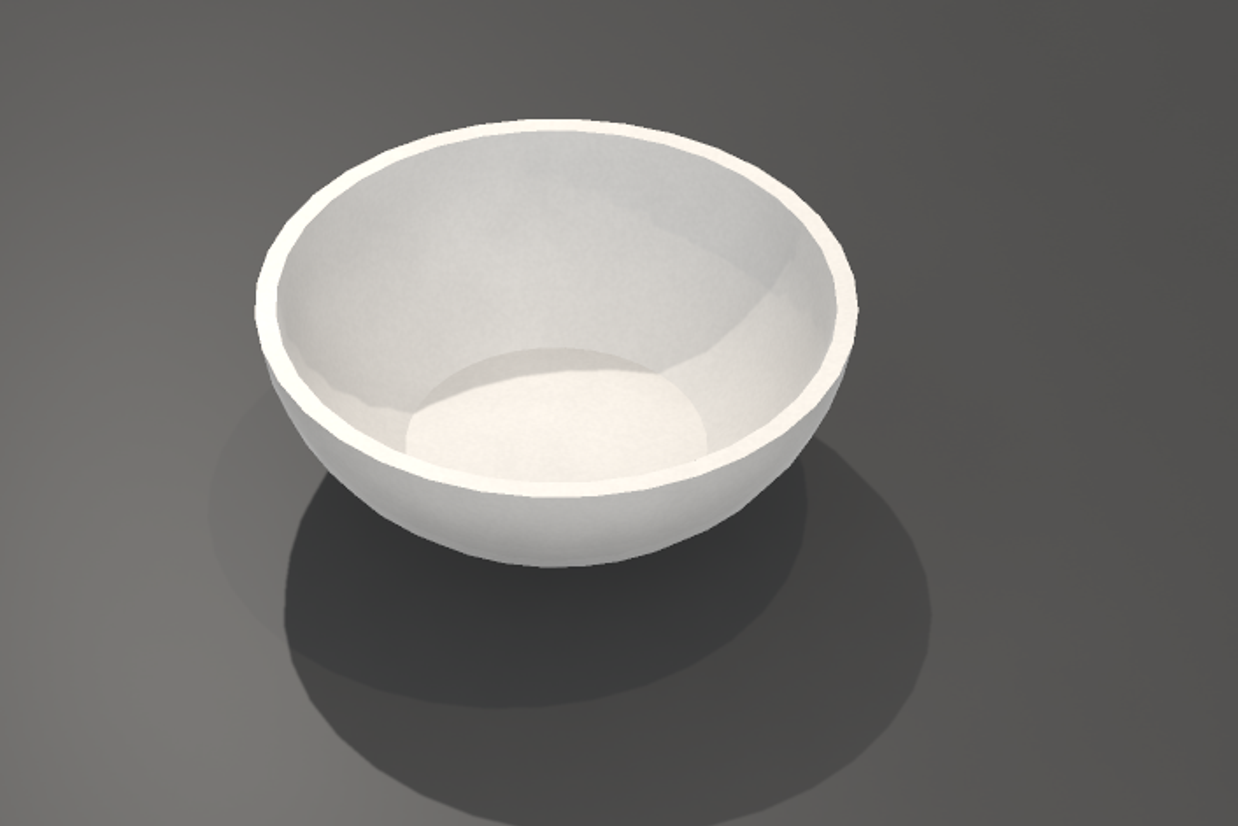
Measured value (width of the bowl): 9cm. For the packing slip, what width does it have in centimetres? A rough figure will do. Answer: 9
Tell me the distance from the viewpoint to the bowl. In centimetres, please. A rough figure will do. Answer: 64
